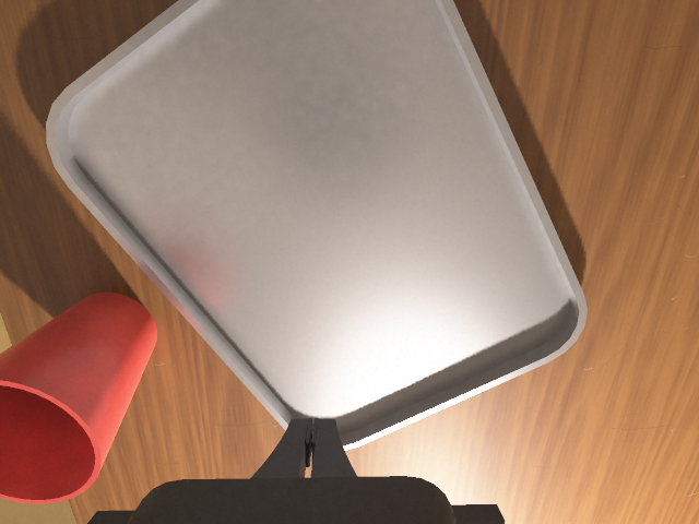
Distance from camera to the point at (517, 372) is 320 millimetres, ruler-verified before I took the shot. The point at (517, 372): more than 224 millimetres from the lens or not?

Yes

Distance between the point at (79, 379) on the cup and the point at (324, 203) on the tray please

164 millimetres

